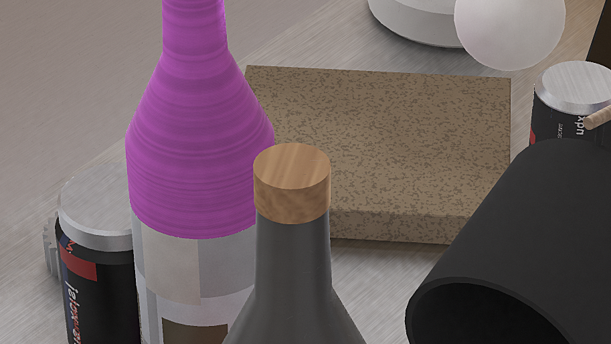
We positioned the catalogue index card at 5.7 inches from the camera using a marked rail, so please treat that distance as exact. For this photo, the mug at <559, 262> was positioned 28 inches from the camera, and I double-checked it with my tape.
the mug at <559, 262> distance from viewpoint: 28 inches
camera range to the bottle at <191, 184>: 36.8 inches
